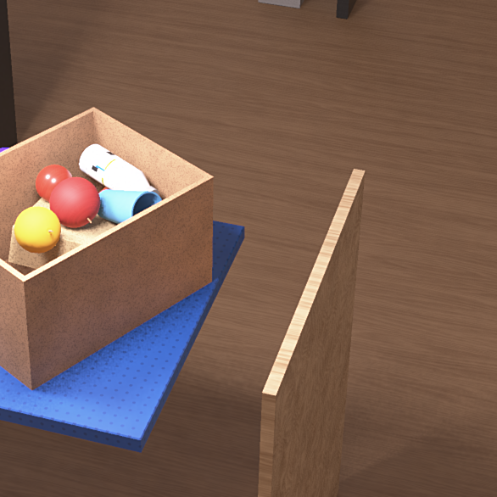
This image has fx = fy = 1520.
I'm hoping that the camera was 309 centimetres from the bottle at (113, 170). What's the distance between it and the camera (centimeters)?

259

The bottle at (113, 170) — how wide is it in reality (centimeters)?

5

